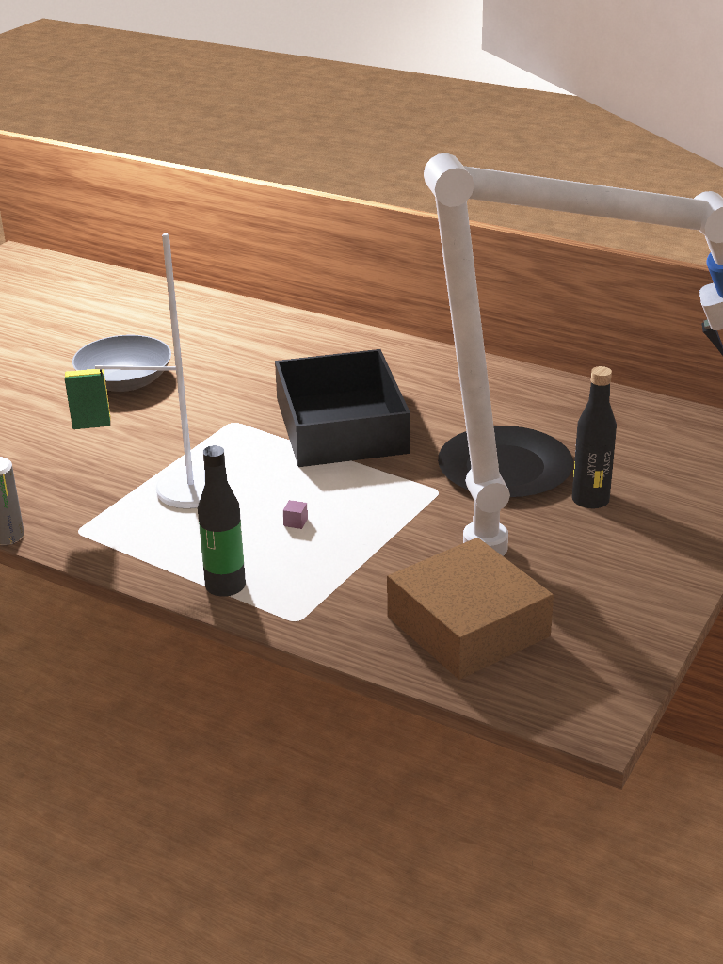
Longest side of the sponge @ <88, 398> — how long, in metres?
roughly 0.1 m
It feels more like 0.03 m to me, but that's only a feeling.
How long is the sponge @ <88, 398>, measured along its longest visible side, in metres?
roughly 0.1 m
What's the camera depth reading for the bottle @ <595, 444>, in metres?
roughly 2.14 m
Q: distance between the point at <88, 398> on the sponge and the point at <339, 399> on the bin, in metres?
roughly 0.52 m
